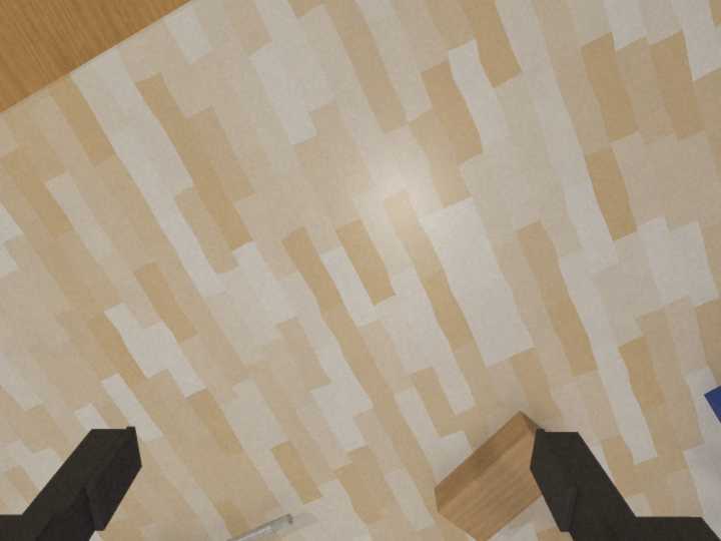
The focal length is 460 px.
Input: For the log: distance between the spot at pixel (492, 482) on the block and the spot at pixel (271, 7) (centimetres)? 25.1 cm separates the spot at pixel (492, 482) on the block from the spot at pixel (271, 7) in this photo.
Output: 25.1
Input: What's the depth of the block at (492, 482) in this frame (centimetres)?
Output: 24.1
